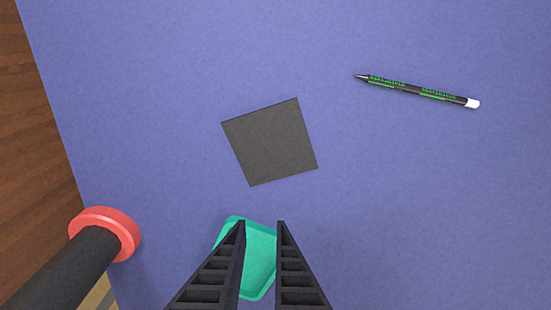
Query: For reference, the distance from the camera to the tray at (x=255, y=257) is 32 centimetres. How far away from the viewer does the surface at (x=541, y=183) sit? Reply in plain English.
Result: The camera depth at the surface at (x=541, y=183) is 25.8 centimetres.
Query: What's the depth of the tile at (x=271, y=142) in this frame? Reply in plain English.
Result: The camera depth at the tile at (x=271, y=142) is 24.4 centimetres.
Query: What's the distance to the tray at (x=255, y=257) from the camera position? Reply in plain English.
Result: The depth of the tray at (x=255, y=257) is 32 centimetres.
